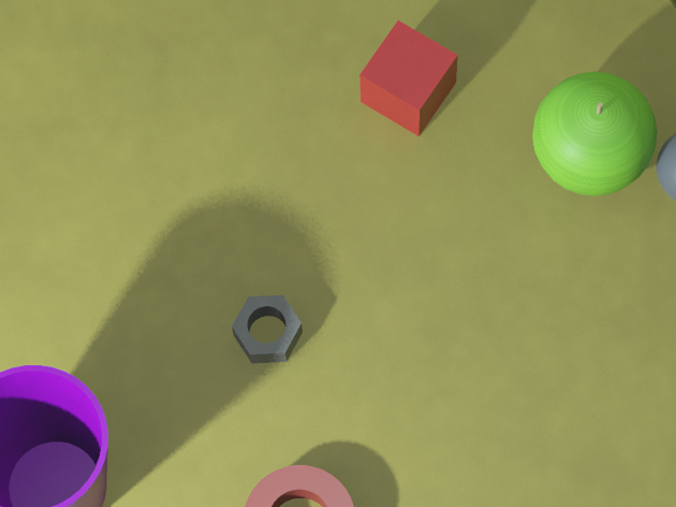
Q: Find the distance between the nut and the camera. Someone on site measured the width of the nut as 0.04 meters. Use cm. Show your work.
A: Actual size: about 4.0 cm, as given
Edge pixels: (232, 329), (302, 329)
Size in the image = 302 - 232 = 70 px
Focal length: about 2510 px
Depth = focal length * actual size / size in the image = 2510 * 4.0 / 70 = 143.4 cm
